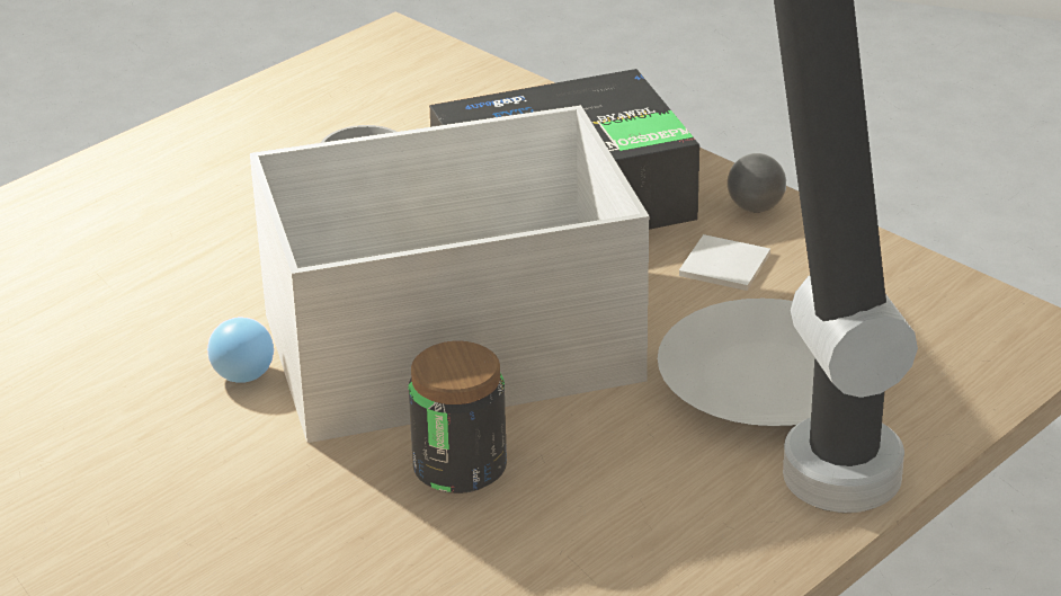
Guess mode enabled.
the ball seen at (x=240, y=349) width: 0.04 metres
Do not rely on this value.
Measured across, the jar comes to 0.08 metres.
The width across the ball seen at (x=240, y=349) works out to 0.06 metres.
